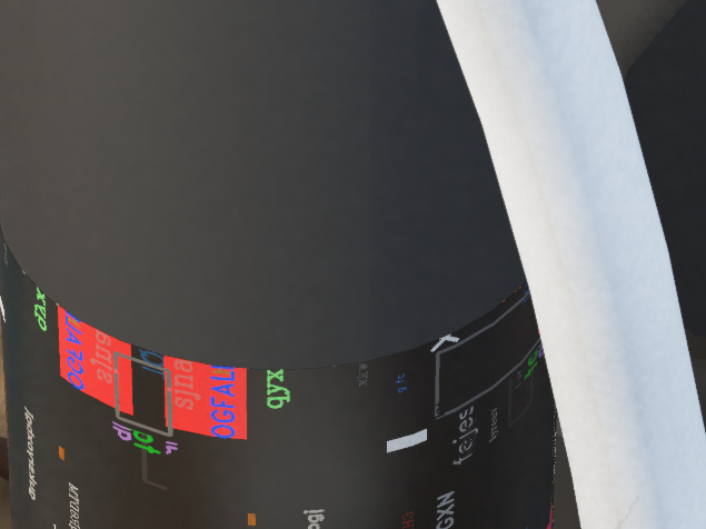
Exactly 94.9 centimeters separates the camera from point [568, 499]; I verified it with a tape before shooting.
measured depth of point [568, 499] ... 94.9 centimeters
